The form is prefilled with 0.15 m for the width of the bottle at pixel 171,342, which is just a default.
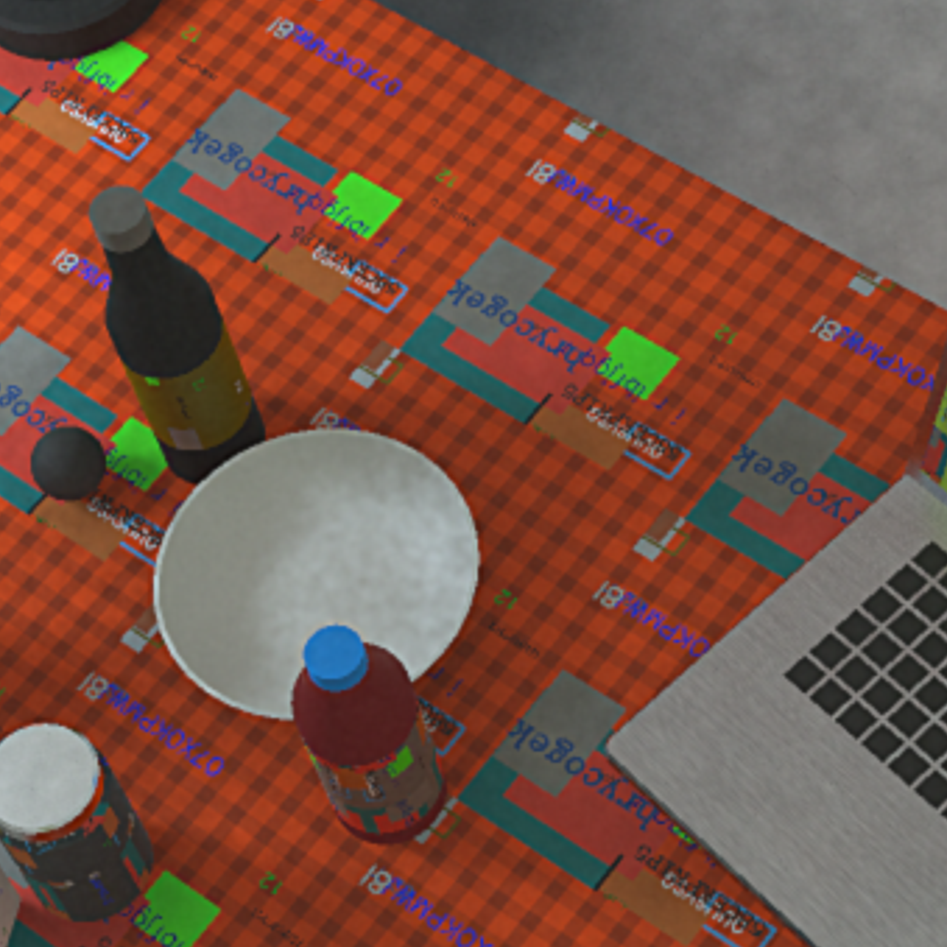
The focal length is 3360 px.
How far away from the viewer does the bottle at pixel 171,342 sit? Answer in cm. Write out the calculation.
Actual size ~ 5.6 cm
Edge pixels: (119, 351), (216, 308)
Size in the image = sqrt((216 - 119)**2 + (351 - 308)**2) = 106 px
Distance = focal length * actual size / size in the image = 3360 * 5.6 / 106 = 177.5 cm
